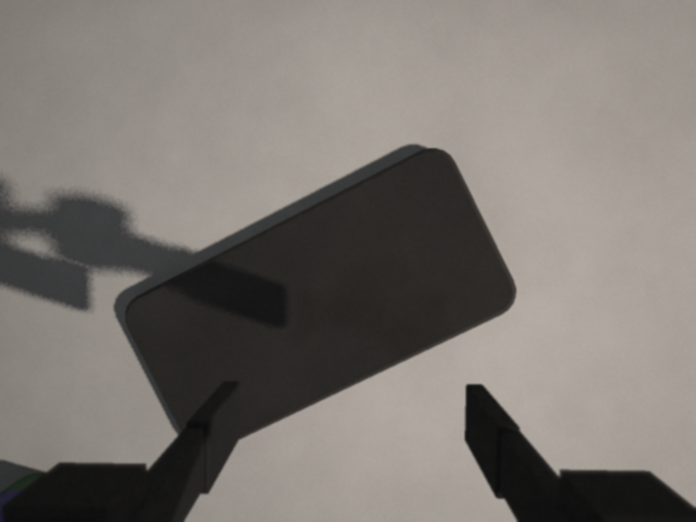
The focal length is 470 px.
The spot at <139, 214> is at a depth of 21 cm.
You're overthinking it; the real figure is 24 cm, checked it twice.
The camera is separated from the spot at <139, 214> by 24 cm.
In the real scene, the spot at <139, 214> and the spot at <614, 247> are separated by 24 cm, point to point.
